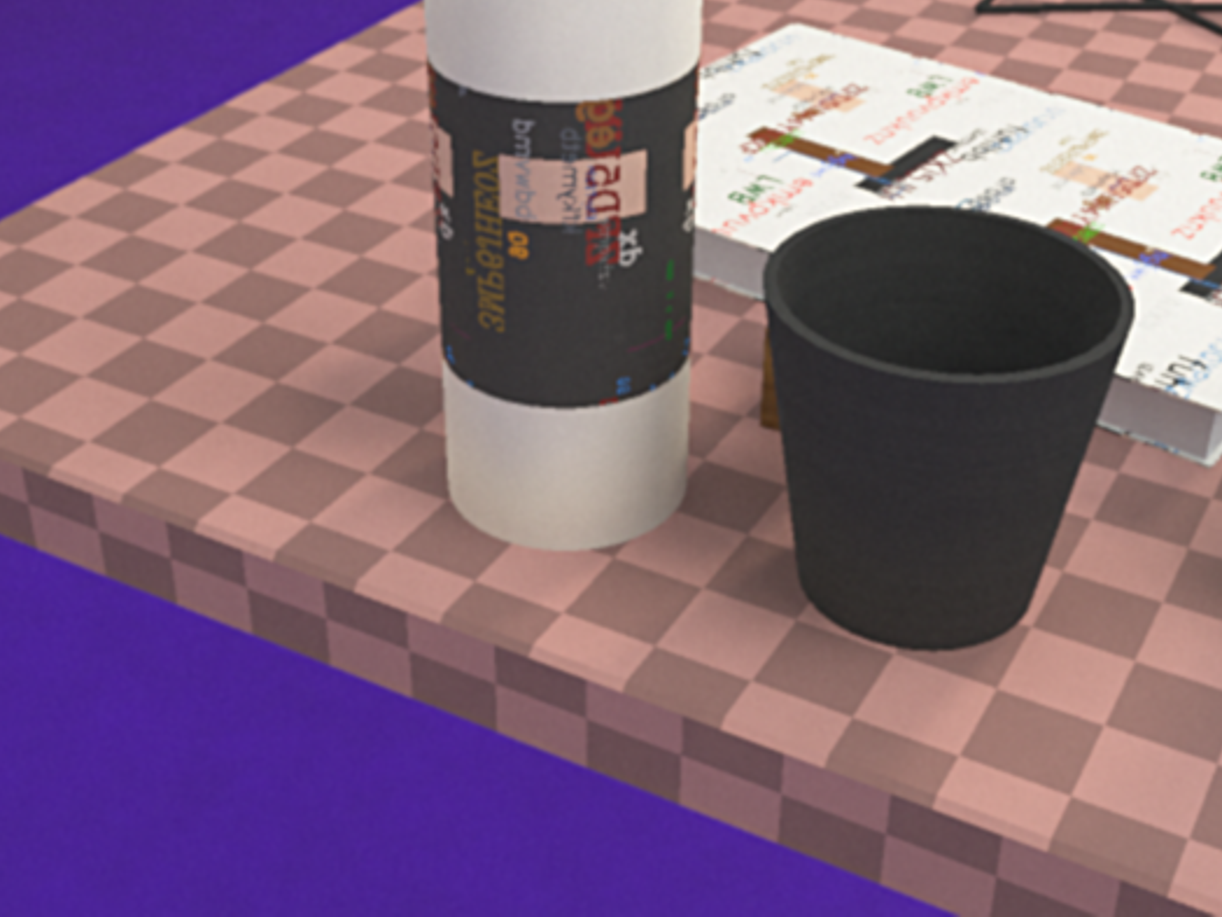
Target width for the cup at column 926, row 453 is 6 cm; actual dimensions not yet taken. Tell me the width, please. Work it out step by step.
Distance ≈ 38.5 cm
Endpoints: (780, 428), (1094, 428)
Span in the image = 1094 - 780 = 314 px
Focal length ≈ 1820 px
True span = distance * span in the image / focal length = 38.5 * 314 / 1820 = 6.6 cm
